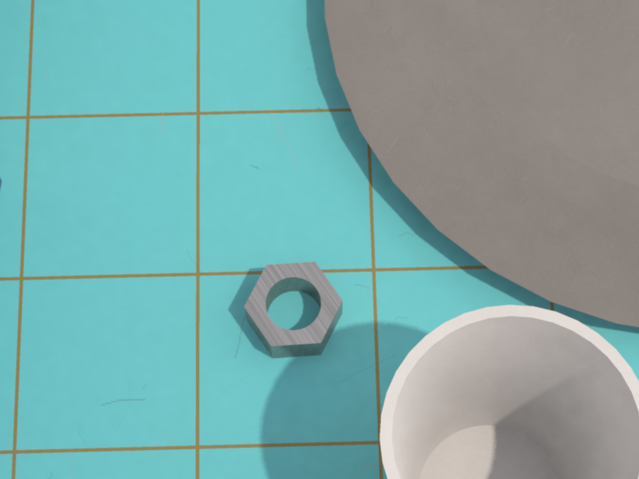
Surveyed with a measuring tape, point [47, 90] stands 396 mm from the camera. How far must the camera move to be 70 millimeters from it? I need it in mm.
326 millimeters

